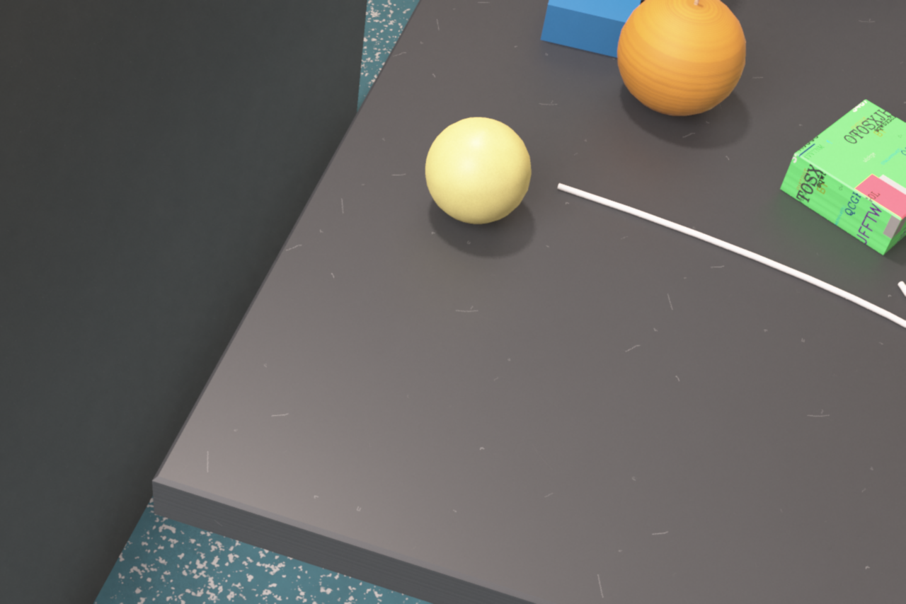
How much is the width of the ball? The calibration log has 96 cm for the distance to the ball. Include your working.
Depth = 96.0 cm (given)
Edge pixels: (440, 207), (515, 133)
Apparent size = √((515 − 440)² + (207 − 133)²) = 105 px
Focal length ≈ 1350 px
True size = depth × apparent size ÷ focal length = 96.0 × 105 ÷ 1350 = 7.5 cm
